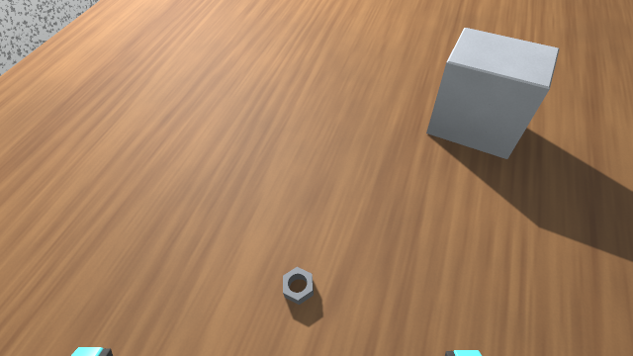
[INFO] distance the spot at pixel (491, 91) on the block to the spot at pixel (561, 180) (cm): 6.4
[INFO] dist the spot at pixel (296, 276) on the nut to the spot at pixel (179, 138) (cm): 11.6
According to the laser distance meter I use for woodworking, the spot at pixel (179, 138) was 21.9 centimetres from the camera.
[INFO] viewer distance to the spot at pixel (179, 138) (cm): 21.9
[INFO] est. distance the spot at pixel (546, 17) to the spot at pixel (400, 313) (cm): 25.6
